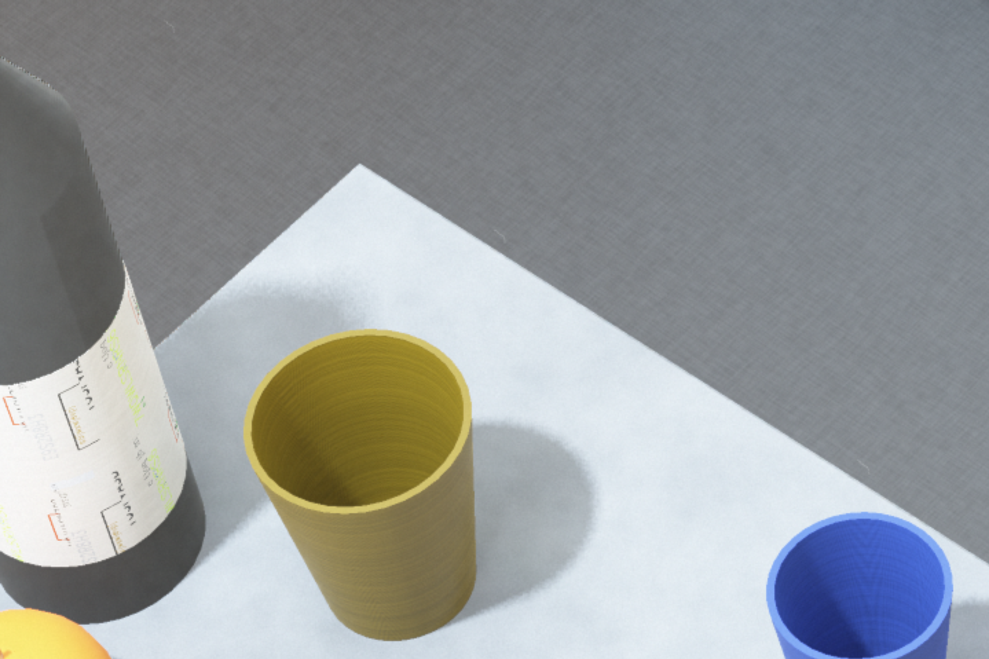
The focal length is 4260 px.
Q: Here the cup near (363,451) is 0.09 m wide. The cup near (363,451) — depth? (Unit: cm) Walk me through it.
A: Real span = 9.0 cm (given)
Endpoints: (264, 488), (473, 482)
Span in pixels = √((473 - 264)² + (488 - 482)²) = 209 px
Depth = focal length × real span / span in pixels = 4260 × 9.0 / 209 = 183.4 cm
